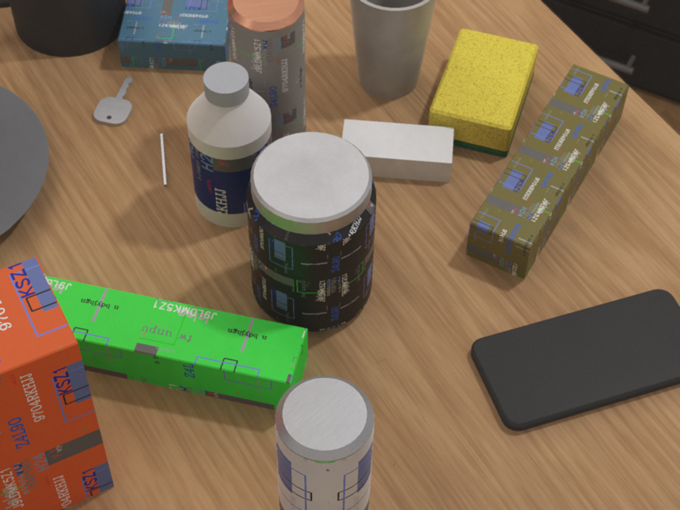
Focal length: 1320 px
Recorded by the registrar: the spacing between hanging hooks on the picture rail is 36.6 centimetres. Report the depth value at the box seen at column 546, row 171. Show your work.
True size ≈ 5.2 cm
Edges: (516, 151), (578, 188)
Size in the image = √((578 - 516)² + (188 - 151)²) = 72 px
Distance from the camera = focal length × true size / size in the image = 1320 × 5.2 / 72 = 95.3 cm
